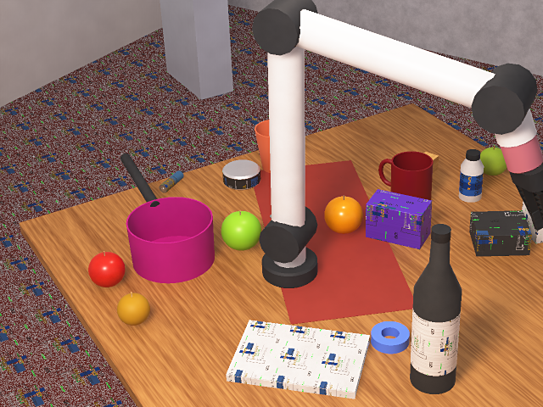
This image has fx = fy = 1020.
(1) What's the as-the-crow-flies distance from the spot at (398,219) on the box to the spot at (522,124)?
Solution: 1.6 ft
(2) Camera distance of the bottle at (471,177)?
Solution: 7.1 ft
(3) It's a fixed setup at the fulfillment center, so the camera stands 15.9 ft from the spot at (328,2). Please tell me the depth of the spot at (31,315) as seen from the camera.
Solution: 10 ft
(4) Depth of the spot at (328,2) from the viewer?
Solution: 15.9 ft
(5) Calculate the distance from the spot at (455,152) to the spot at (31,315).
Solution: 4.6 ft
